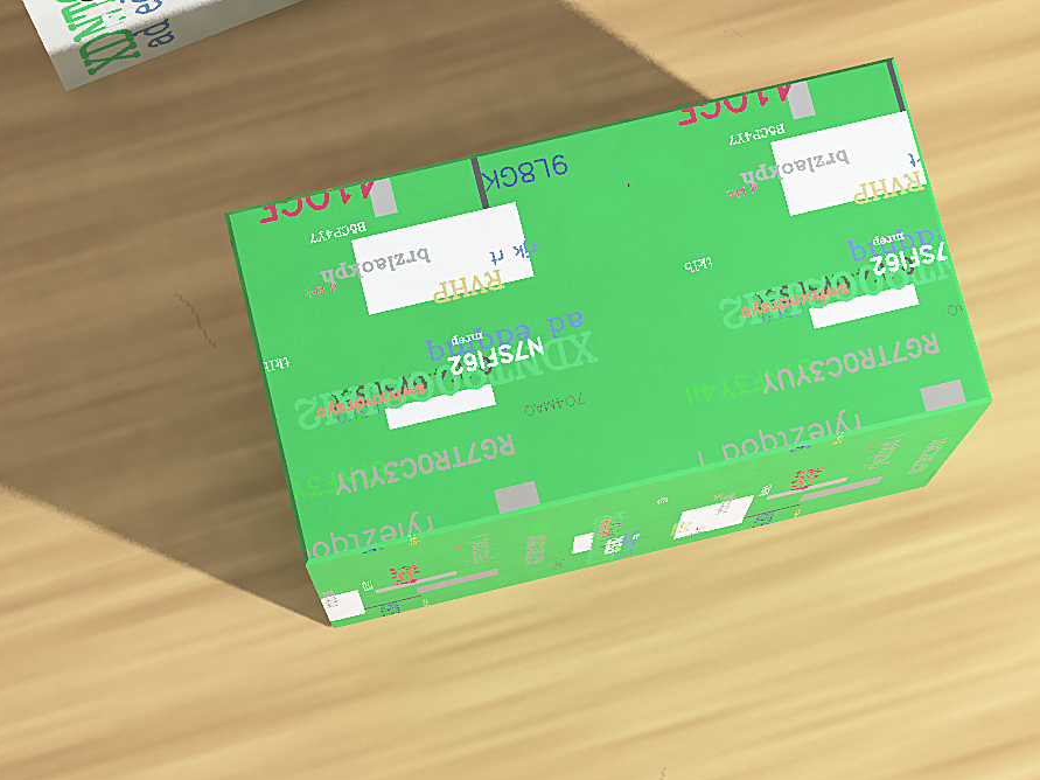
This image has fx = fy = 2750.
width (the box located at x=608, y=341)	5 in
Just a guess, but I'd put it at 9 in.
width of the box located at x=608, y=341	5 in
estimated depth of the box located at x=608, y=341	18 in
